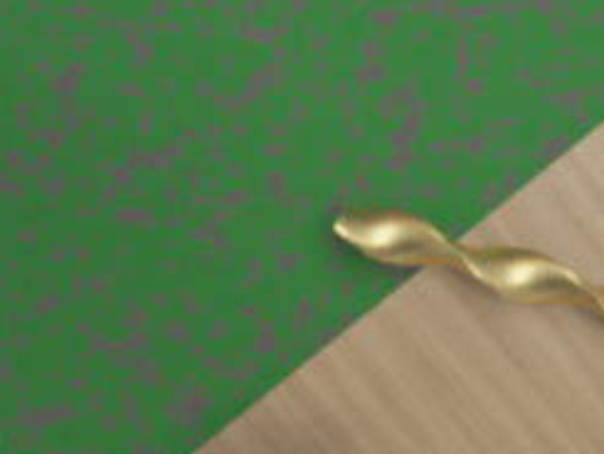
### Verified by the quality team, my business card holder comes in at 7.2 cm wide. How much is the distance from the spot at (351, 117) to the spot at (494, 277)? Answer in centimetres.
About 3 cm

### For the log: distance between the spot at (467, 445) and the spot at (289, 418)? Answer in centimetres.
About 2.5 cm

